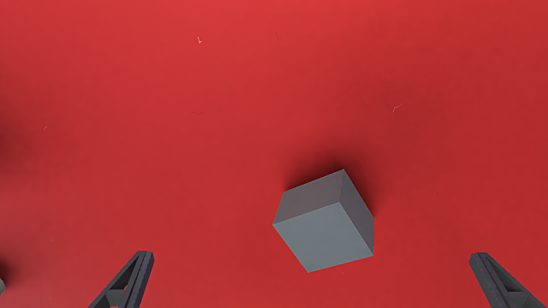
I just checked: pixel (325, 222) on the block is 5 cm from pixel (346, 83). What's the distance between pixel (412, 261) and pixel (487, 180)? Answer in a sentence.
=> It comes to 5 cm.
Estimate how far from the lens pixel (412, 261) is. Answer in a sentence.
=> It's 17 cm away.
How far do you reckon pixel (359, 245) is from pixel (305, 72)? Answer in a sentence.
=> I get 7 cm.
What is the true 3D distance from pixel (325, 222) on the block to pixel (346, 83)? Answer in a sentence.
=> It comes to 5 cm.
